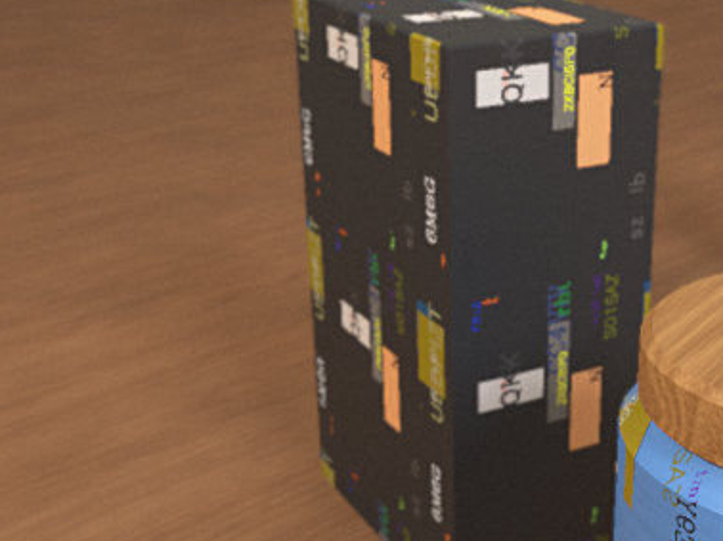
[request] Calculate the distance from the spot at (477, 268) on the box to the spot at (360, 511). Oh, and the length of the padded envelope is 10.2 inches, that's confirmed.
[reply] 4.7 inches
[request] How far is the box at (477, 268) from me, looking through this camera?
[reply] 12.7 inches
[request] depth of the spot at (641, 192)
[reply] 13.3 inches
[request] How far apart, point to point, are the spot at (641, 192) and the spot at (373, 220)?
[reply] 2.9 inches
